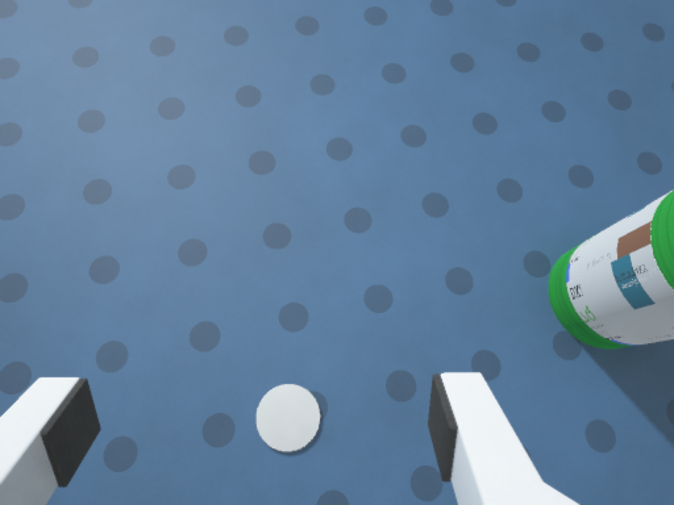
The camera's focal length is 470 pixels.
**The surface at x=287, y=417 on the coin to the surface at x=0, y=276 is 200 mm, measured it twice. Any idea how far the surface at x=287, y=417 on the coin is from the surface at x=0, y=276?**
200 mm

